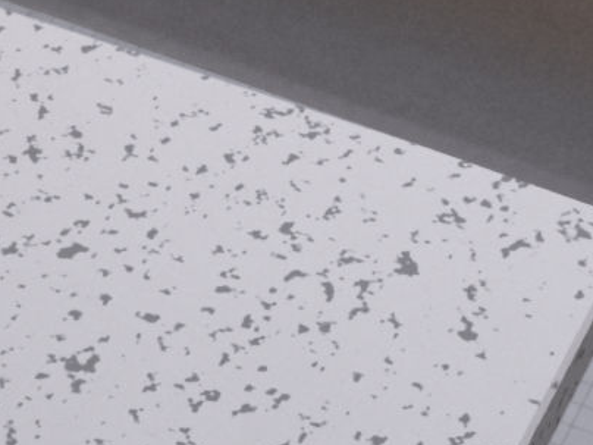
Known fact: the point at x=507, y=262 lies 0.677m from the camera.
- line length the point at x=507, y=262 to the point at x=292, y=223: 0.077m
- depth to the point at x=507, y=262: 0.677m
